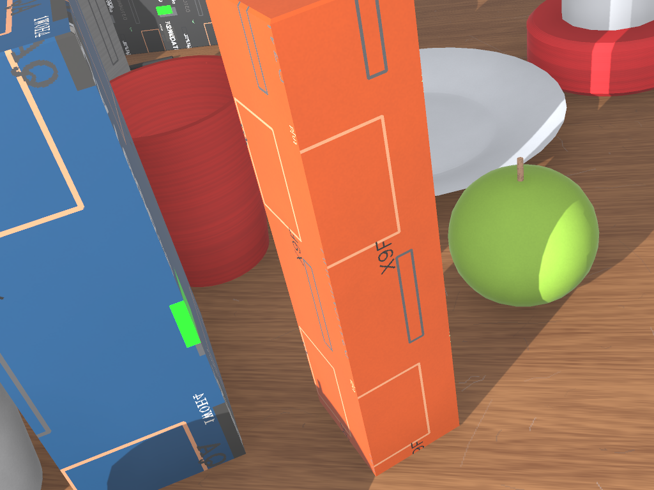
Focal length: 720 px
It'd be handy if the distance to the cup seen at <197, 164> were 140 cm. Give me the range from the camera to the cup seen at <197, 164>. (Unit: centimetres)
About 31.7 cm.
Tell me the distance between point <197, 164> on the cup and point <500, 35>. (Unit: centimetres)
About 31.8 cm.
